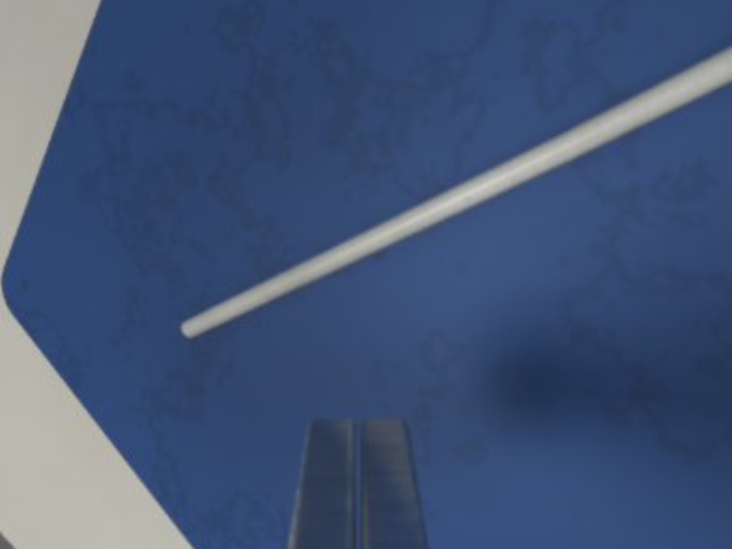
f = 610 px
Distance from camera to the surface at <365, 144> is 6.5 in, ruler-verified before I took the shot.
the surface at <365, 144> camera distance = 6.5 in
